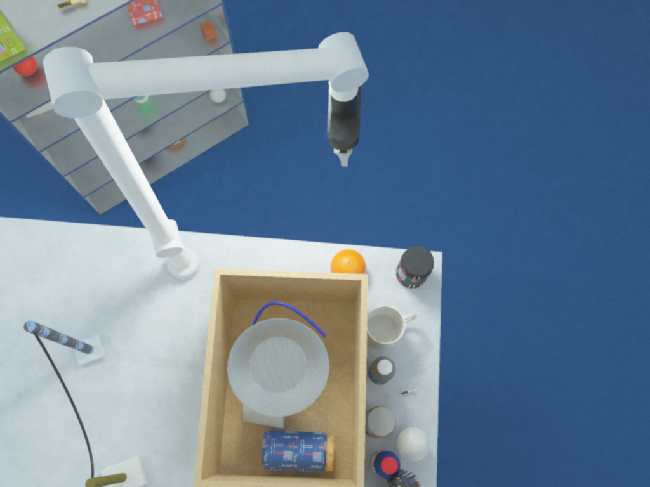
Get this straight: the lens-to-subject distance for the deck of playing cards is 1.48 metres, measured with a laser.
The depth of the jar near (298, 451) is 1.25 metres.
